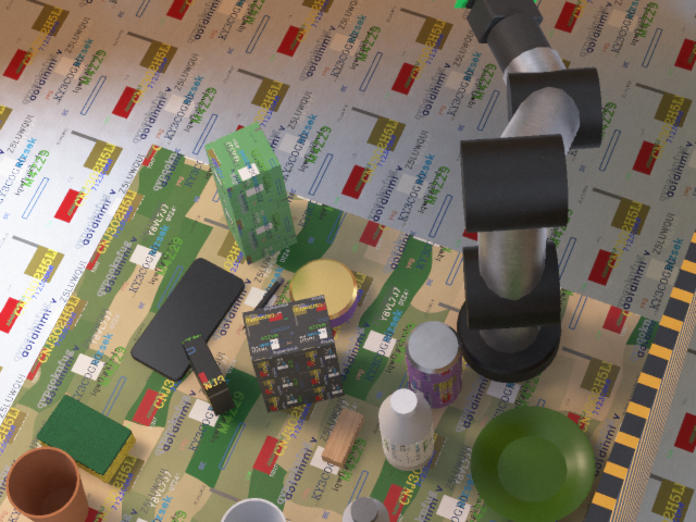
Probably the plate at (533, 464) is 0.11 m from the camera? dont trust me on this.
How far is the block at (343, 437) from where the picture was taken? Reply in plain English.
The camera sees the block at (343, 437) at a depth of 1.99 m.

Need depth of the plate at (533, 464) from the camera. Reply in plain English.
The plate at (533, 464) sits 1.98 m from the camera.

